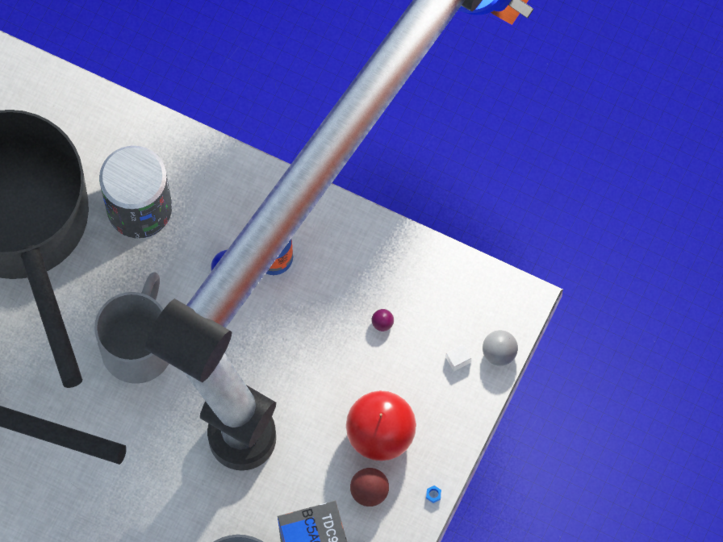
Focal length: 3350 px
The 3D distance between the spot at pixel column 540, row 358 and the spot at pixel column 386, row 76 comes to 1.3 metres.
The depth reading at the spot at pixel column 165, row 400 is 3.72 metres.
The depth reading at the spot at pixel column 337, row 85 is 4.71 metres.
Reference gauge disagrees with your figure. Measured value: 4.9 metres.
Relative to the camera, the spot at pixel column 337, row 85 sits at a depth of 4.9 metres.
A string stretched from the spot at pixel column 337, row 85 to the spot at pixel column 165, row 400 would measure 1.14 metres.
